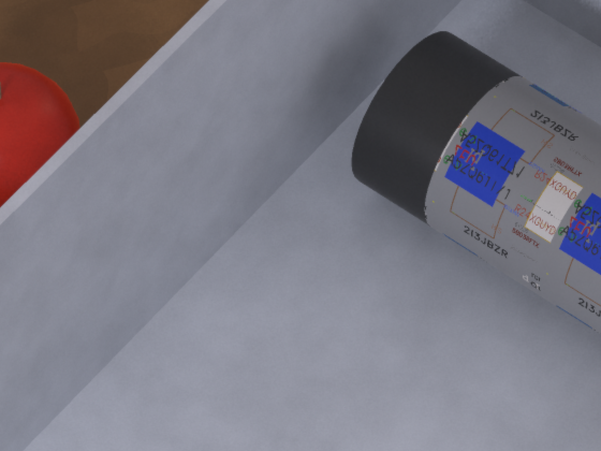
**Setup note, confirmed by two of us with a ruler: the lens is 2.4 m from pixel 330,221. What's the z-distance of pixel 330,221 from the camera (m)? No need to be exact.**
The distance from the camera to pixel 330,221 is 2.4 m.

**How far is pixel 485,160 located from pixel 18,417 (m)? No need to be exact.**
The straight-line distance between pixel 485,160 and pixel 18,417 is 0.2 m.

